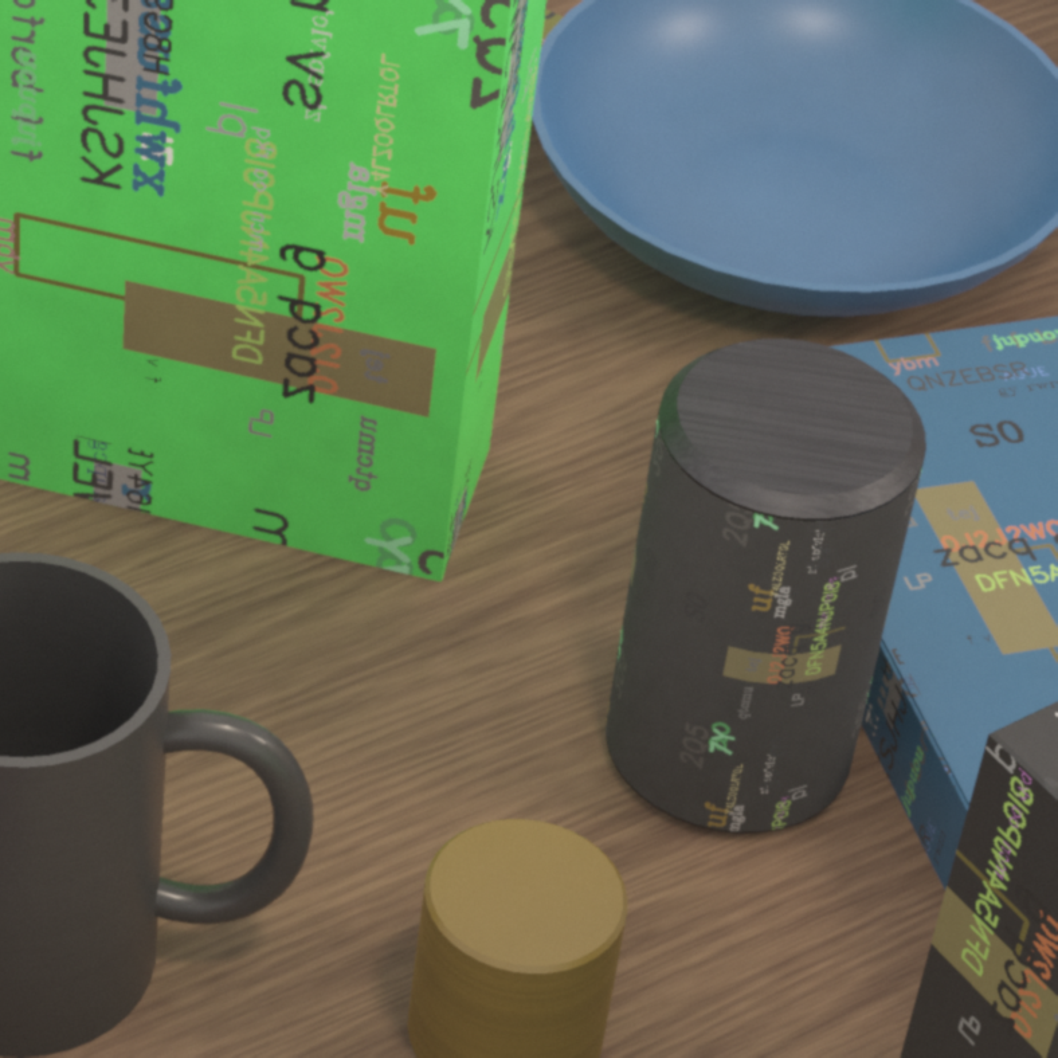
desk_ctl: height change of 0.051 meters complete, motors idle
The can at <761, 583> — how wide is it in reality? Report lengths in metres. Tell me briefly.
The can at <761, 583> measures 0.065 meters across.

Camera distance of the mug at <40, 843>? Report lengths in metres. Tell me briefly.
The range from the camera to the mug at <40, 843> is 0.86 meters.

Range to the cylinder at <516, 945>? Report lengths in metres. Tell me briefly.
The cylinder at <516, 945> is at a depth of 0.874 meters.

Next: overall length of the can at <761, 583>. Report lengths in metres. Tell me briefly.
Along its longest axis, the can at <761, 583> measures 0.133 meters.

